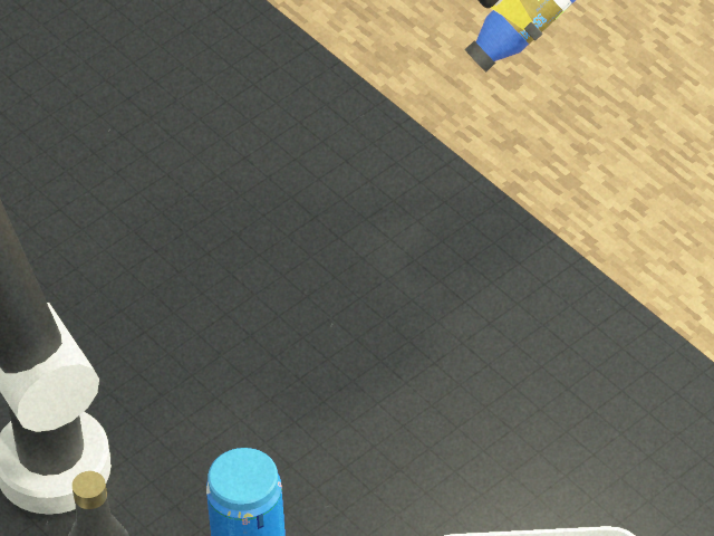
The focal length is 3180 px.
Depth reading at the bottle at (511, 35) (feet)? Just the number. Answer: 9.9
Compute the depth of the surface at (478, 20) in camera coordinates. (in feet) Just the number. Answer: 15.4
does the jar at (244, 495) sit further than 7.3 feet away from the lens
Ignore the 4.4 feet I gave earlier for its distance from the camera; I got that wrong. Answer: yes
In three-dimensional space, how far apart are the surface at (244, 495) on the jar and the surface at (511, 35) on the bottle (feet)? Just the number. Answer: 1.6
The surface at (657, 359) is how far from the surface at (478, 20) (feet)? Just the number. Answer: 5.2
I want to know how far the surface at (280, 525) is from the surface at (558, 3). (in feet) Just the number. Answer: 1.8
